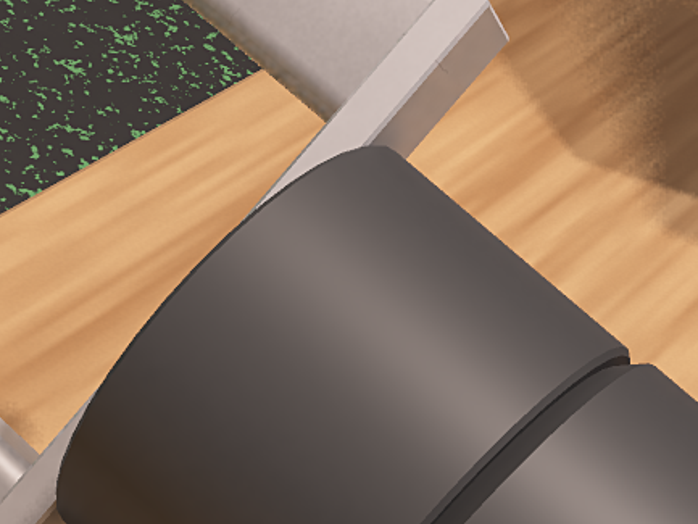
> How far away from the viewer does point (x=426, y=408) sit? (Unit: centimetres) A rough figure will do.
27
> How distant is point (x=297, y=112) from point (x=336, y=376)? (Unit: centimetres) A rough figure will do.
25
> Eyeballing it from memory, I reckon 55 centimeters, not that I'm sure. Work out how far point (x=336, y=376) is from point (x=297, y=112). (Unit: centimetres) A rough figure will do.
25
